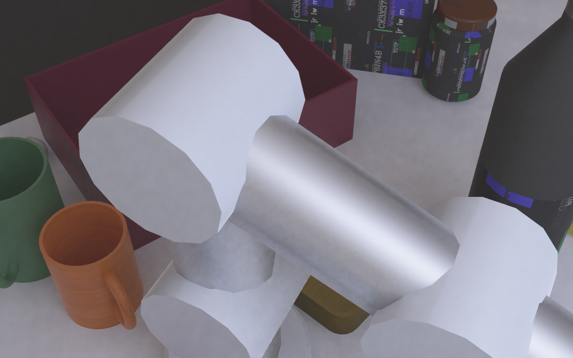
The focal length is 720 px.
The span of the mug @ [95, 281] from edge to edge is 71 mm.
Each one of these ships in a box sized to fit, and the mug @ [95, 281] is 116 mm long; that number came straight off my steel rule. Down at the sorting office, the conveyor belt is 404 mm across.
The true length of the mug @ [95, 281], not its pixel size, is 116 mm.
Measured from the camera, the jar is 798 mm away.
